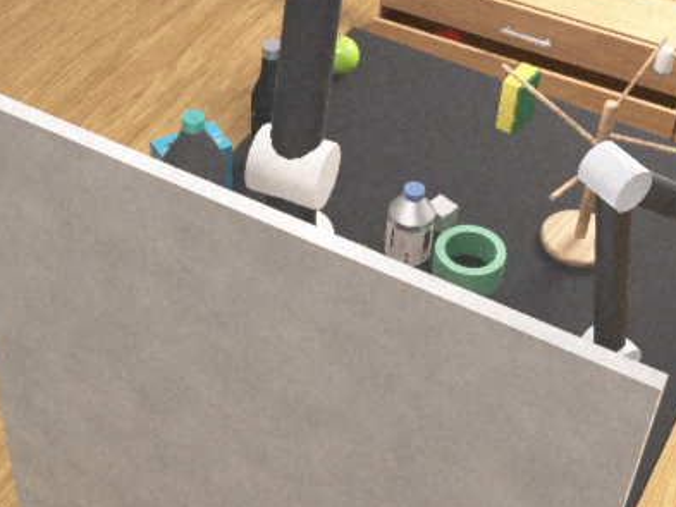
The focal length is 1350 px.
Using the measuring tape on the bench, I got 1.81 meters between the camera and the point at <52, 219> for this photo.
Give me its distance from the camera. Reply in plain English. 1.81 meters.
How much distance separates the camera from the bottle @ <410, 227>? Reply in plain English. The depth is 2.33 meters.
